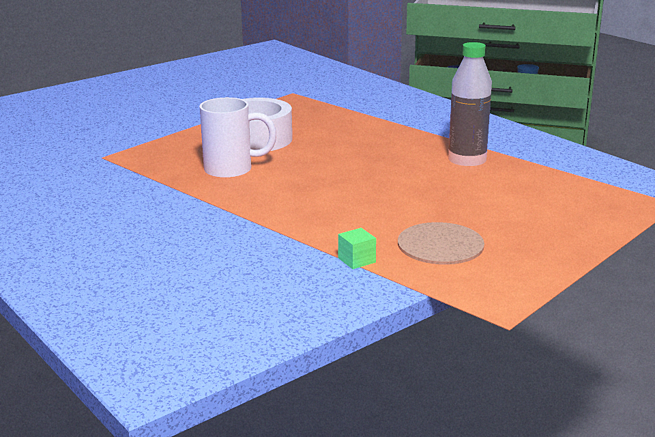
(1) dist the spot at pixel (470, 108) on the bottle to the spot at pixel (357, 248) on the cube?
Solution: Roughly 34 cm in a straight line.
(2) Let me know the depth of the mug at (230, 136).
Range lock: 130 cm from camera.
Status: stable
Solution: 130 cm, going by the figure you gave.
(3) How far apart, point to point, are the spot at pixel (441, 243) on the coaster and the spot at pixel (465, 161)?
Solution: 26 cm
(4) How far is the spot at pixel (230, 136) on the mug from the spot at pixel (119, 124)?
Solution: It comes to 30.9 cm.
